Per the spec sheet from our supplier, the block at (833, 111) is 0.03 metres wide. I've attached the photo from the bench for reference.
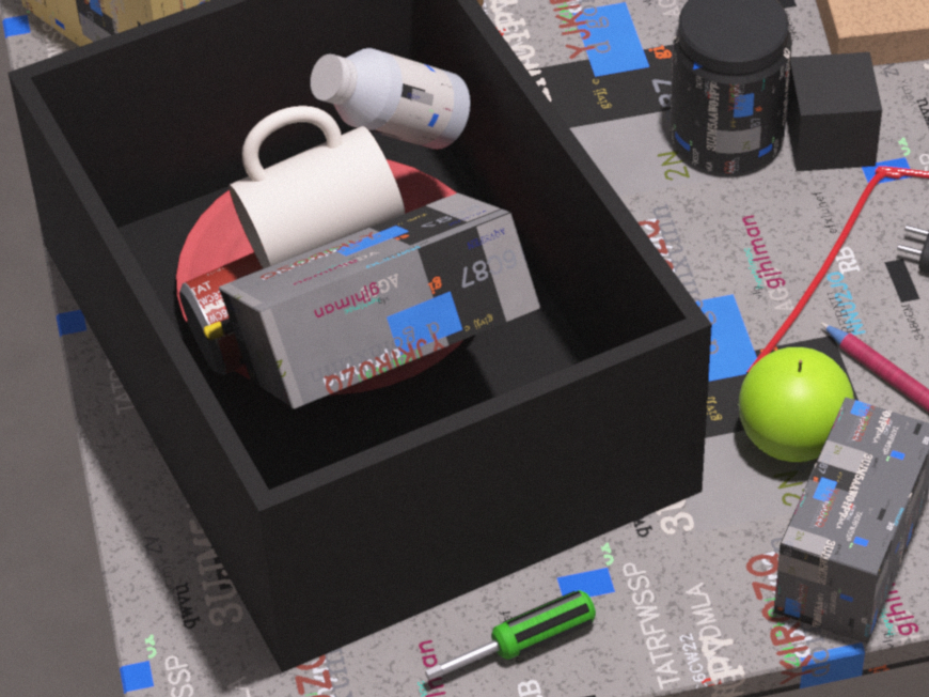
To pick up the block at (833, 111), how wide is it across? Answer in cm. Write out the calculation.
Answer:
Actual span = 3.0 cm (your figure)
There's nothing to calculate: the width is 3.0 cm.
